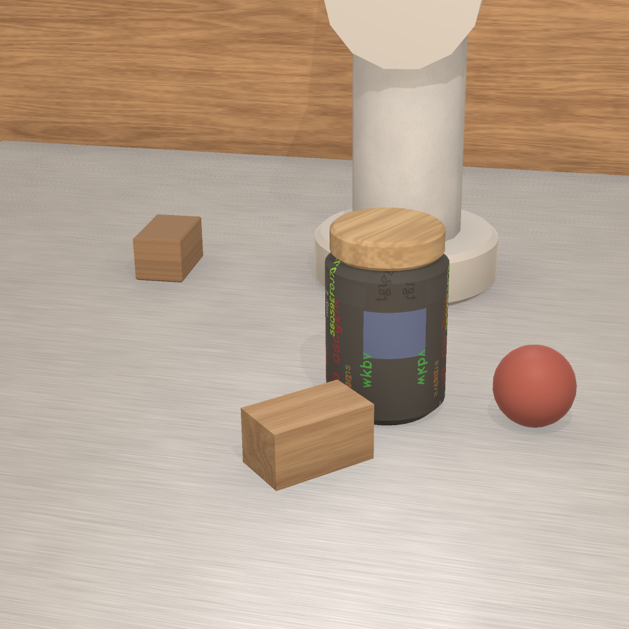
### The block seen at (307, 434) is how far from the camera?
Approximately 55.8cm.

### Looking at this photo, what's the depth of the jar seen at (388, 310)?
Close to 58.6cm.

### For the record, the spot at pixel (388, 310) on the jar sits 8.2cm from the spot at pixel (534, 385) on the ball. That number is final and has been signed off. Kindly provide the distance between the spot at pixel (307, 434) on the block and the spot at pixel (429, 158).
It comes to 25.5cm.

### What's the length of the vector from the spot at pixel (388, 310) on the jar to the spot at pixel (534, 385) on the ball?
It comes to 8.2cm.

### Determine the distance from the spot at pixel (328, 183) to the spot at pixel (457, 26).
I get 33.8cm.

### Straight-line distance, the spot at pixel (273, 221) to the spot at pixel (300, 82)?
It comes to 19.9cm.

